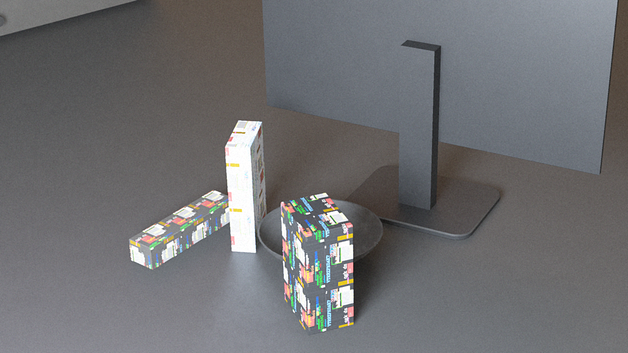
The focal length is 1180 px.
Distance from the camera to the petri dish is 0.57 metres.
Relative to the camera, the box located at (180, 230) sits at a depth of 1.77 metres.
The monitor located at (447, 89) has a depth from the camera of 1.79 metres.
